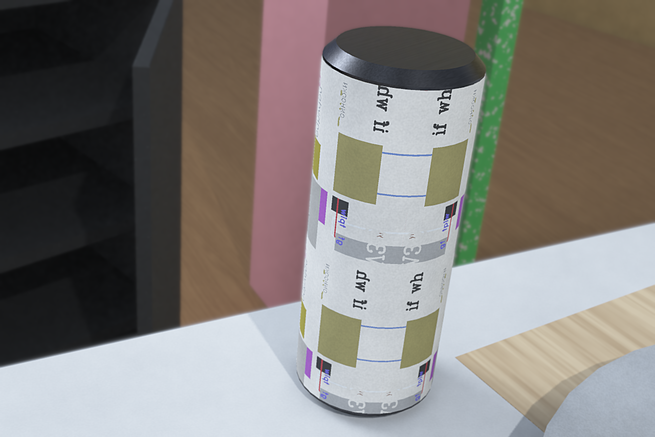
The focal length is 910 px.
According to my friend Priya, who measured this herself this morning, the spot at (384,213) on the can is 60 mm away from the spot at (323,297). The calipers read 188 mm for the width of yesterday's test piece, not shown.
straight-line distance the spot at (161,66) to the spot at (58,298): 702 mm
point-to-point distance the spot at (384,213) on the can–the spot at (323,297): 60 mm
